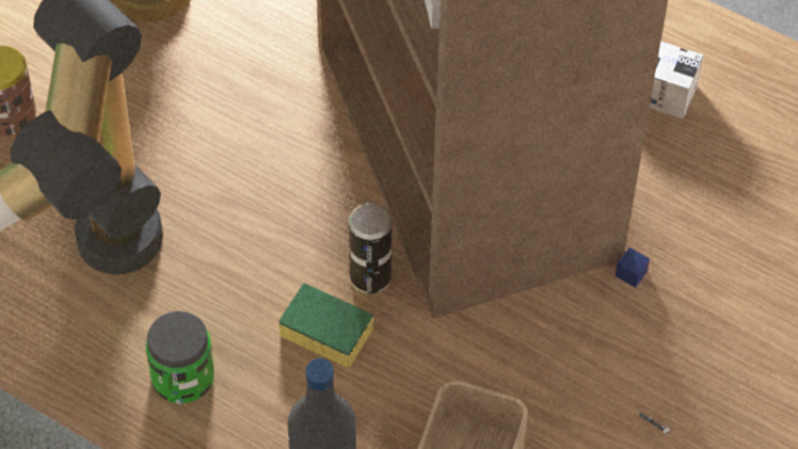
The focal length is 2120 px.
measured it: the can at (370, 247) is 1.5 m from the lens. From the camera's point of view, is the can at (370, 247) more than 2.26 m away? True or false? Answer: False
